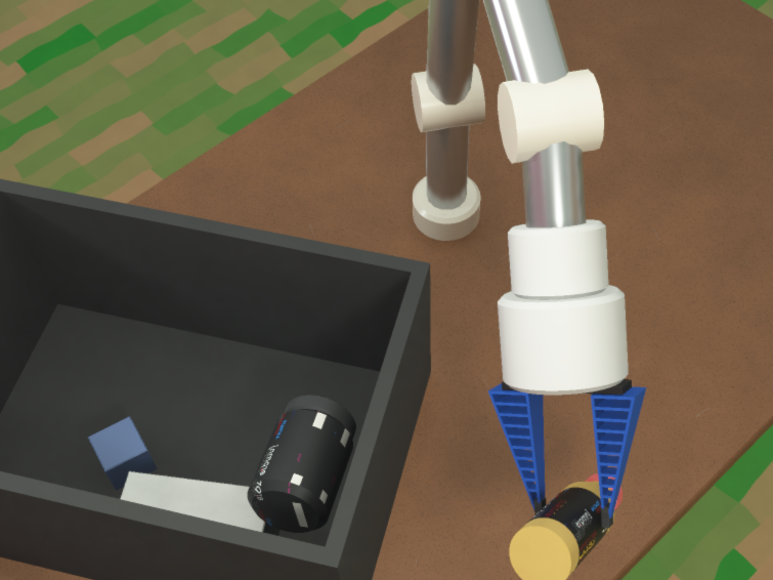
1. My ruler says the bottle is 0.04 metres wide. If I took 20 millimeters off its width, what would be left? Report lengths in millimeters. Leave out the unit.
20
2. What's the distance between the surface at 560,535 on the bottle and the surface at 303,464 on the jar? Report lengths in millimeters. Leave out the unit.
223
